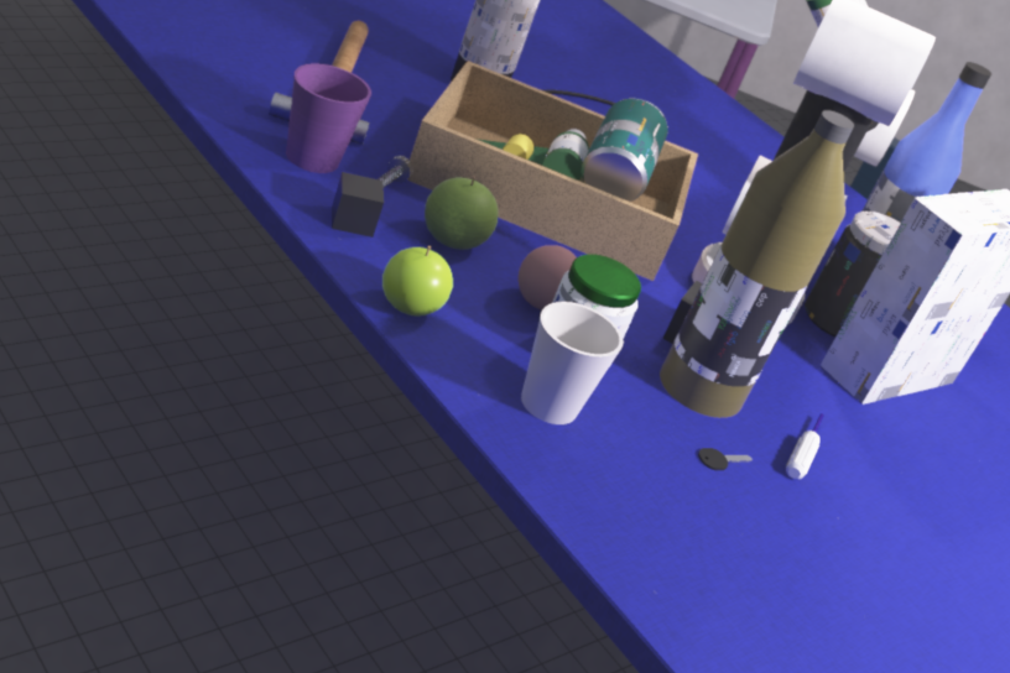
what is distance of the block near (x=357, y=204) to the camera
1337 mm

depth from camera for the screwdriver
1257 mm

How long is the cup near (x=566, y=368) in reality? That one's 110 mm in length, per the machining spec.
110 mm

